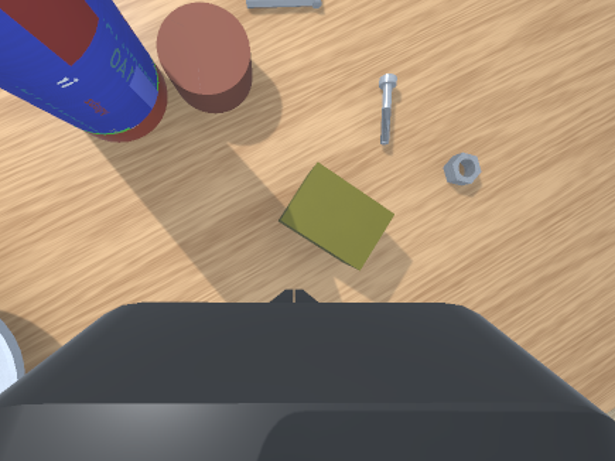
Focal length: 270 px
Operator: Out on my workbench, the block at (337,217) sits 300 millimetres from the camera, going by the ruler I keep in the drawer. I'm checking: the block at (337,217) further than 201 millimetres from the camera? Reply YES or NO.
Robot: YES
